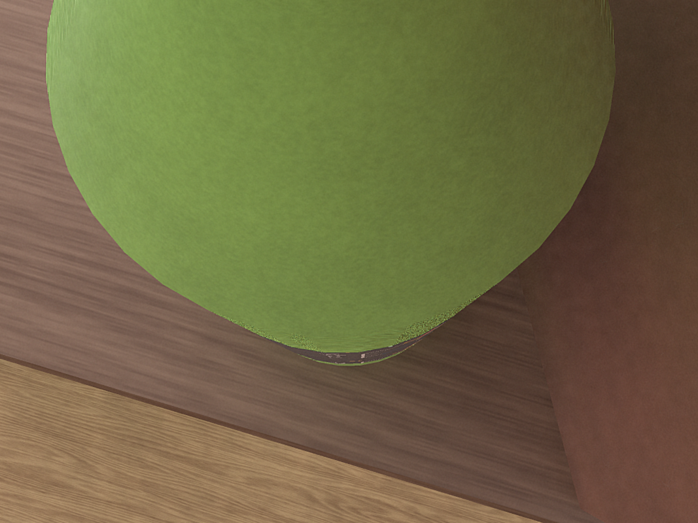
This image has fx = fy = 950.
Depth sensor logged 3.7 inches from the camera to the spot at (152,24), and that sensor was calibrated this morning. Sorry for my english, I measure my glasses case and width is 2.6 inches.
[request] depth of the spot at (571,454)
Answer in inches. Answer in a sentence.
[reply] That's 12.6 inches.
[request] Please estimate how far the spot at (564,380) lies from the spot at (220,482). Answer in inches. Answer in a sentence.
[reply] It comes to 27.1 inches.
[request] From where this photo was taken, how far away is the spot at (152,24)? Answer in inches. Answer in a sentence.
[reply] It's 3.7 inches, as stated.
